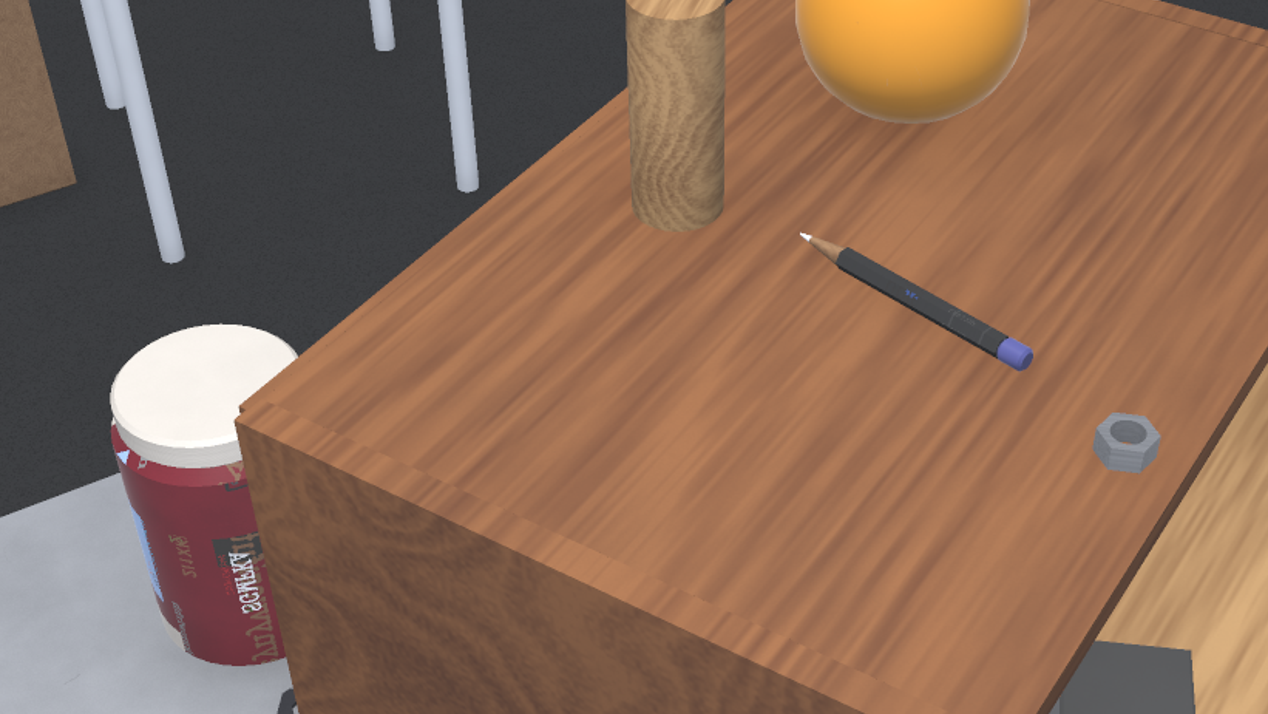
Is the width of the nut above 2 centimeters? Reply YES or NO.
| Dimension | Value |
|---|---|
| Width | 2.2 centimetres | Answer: YES.
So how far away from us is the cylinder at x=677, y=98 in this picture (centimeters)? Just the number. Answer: 74.2
